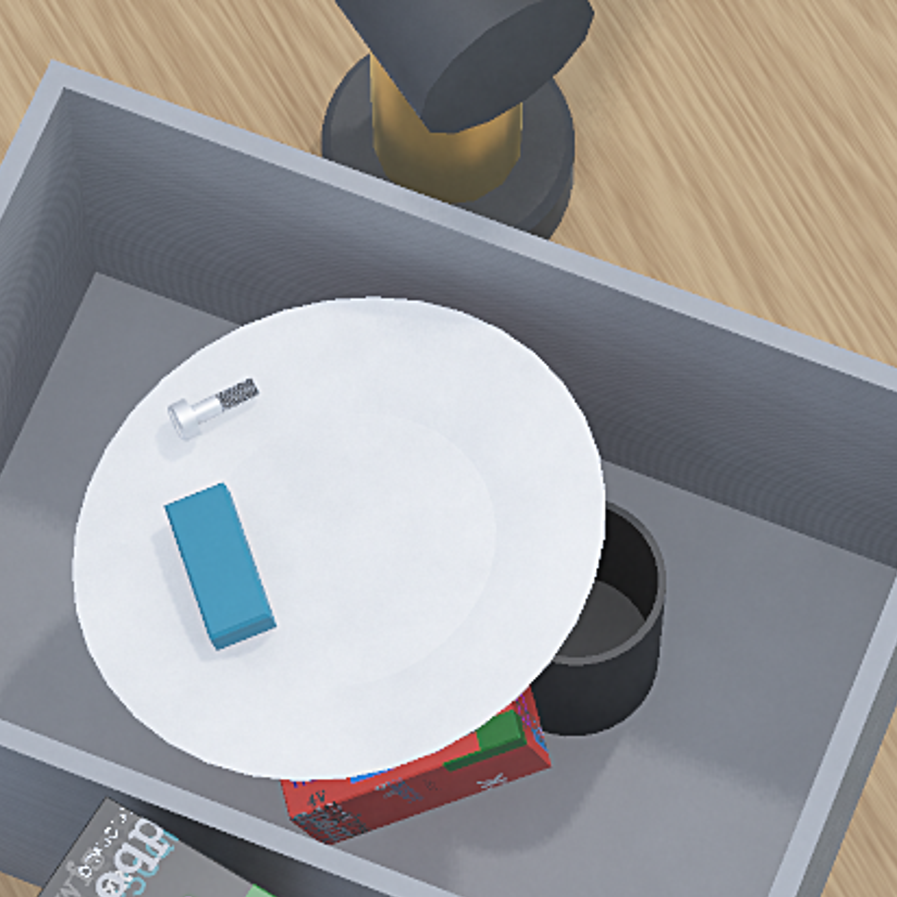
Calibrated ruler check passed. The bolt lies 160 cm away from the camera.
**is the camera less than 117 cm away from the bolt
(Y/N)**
N

